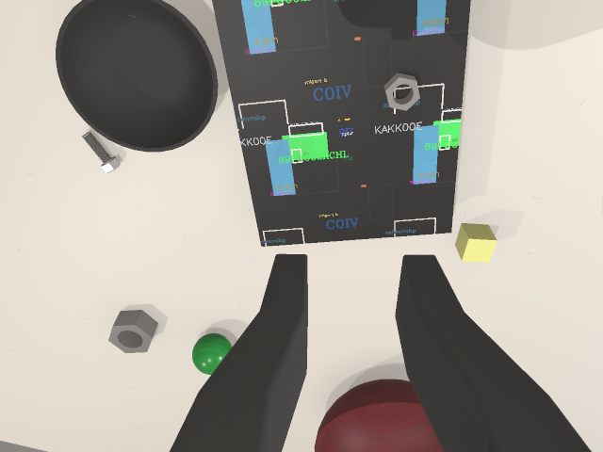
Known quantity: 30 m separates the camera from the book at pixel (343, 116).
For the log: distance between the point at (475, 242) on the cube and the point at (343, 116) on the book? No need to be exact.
15 centimeters
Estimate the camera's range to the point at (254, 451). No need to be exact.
7 centimeters
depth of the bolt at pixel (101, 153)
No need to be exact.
35 centimeters
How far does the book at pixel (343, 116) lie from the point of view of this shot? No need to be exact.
Roughly 30 centimeters. The 30 m figure must have the wrong number or unit.
